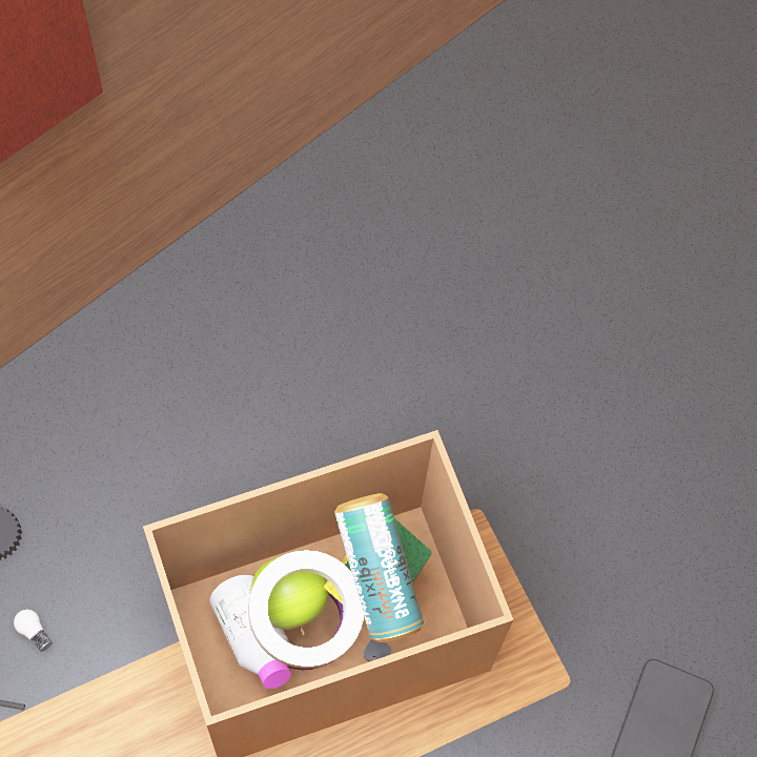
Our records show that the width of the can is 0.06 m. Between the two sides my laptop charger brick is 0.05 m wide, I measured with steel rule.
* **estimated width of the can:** 0.06 m.
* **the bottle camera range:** 1.92 m.
